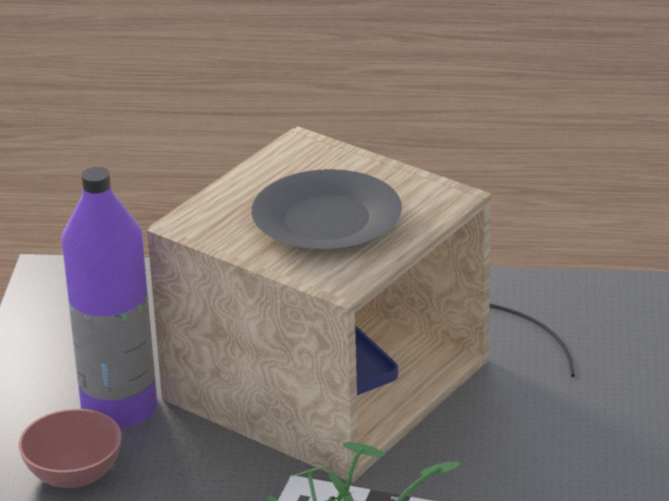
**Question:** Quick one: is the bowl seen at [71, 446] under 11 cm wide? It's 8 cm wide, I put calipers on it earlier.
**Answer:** yes

